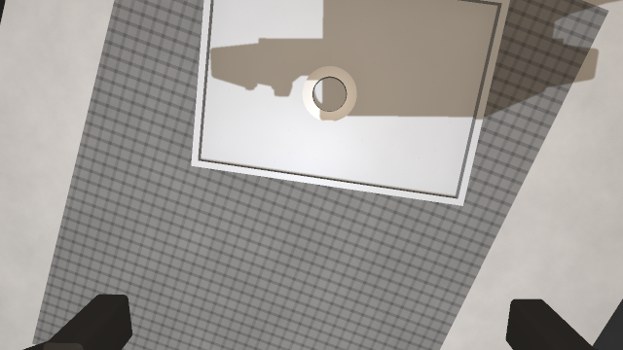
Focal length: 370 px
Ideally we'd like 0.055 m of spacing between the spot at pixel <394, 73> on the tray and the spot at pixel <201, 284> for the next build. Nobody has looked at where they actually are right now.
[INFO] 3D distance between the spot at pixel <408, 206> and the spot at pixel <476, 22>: 0.186 m
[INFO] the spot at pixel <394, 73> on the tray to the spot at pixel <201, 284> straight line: 0.303 m
